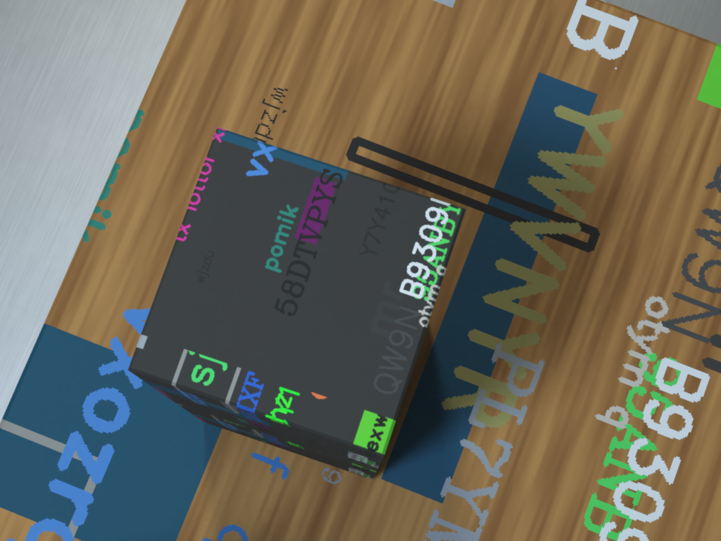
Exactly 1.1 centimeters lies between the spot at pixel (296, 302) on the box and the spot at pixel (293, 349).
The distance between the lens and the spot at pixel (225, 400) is 31.6 centimeters.
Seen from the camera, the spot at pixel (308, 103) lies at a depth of 50.1 centimeters.
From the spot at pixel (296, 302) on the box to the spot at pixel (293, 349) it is 1.1 centimeters.
